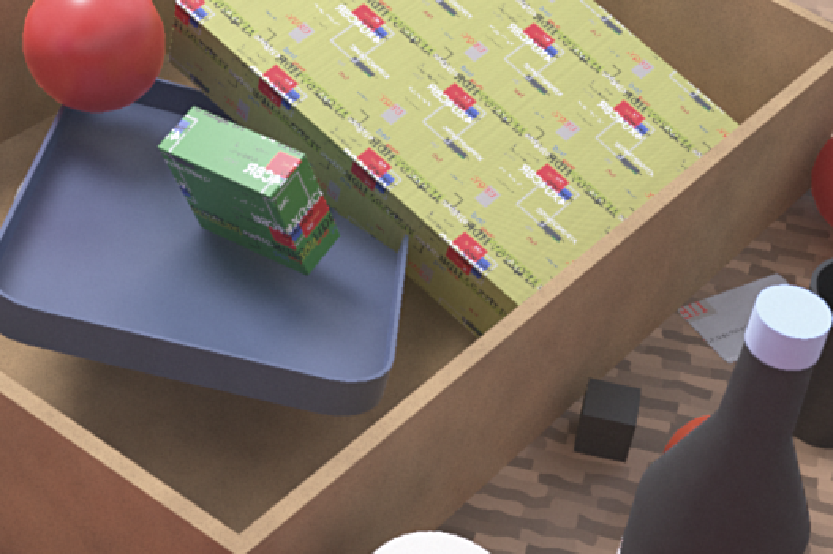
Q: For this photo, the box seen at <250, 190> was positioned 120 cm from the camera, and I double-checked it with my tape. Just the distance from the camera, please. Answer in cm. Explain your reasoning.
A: Distance from the camera = 120.0 cm, as given
There's nothing to calculate: the depth is 120.0 cm.
